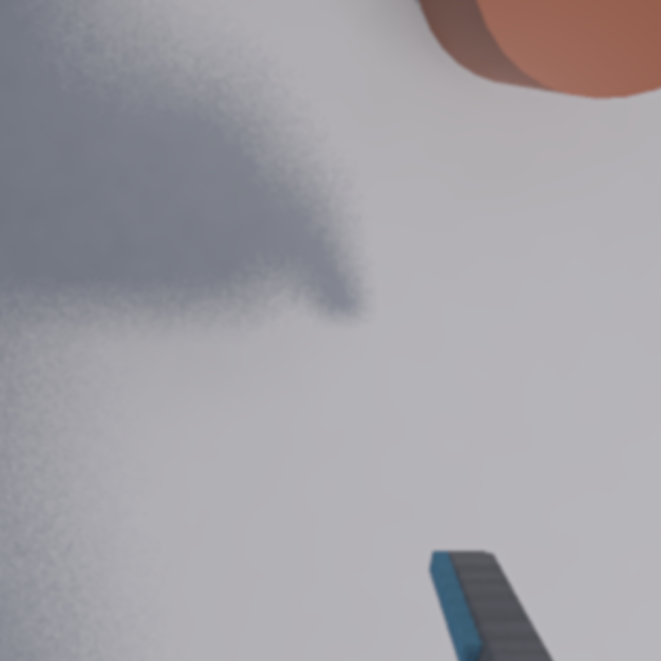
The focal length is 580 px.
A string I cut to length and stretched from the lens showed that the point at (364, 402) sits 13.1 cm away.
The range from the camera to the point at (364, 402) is 13.1 cm.
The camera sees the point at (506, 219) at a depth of 11.6 cm.
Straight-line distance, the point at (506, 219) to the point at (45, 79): 8.7 cm.
